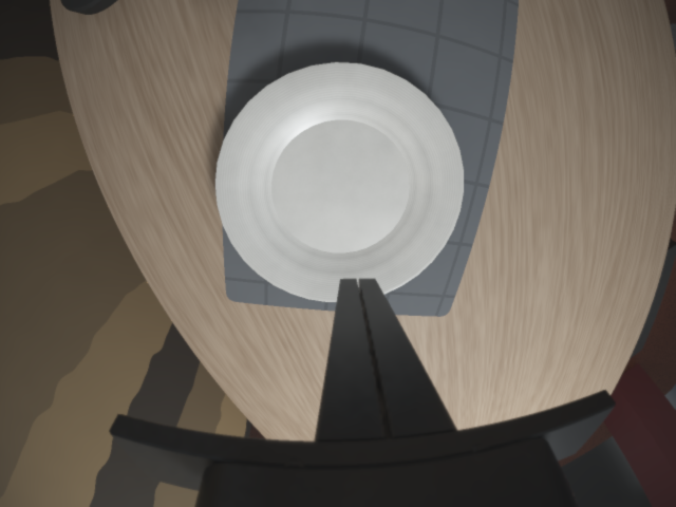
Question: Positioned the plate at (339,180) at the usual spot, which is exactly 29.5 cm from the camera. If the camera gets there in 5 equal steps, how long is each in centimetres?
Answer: 5.9 cm.

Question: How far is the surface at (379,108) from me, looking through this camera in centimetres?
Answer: 25.8 cm.

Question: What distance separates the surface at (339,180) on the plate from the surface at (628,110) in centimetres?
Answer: 43.6 cm.

